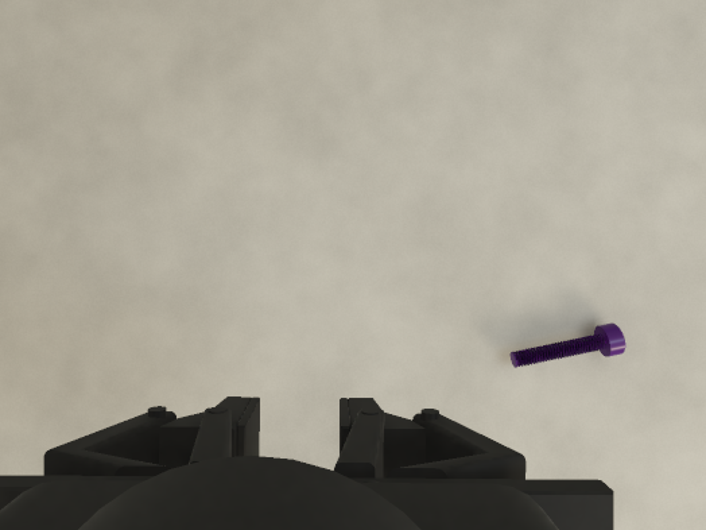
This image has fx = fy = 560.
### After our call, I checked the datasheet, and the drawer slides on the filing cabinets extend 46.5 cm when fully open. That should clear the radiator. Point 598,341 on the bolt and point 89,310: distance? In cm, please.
Between point 598,341 on the bolt and point 89,310, the distance is 25 cm.

